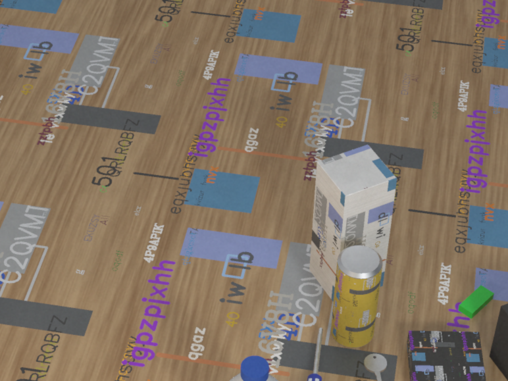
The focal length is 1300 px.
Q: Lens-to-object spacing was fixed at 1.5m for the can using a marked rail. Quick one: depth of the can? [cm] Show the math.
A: Distance from the camera ≈ 150.0 cm (from the question)
So the depth is 150.0 cm.
